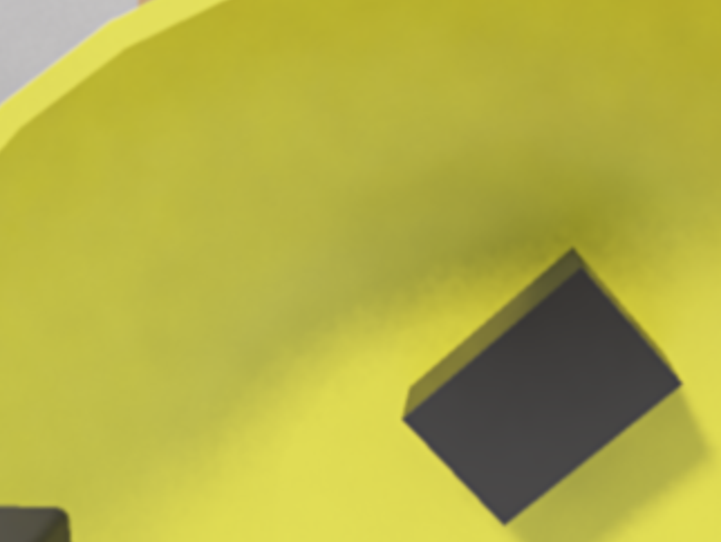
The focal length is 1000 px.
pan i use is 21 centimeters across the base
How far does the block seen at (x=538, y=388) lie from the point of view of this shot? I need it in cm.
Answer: 13.8 centimeters
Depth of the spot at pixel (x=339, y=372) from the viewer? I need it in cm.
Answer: 15.8 centimeters
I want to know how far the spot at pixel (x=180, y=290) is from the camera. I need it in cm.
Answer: 14.8 centimeters
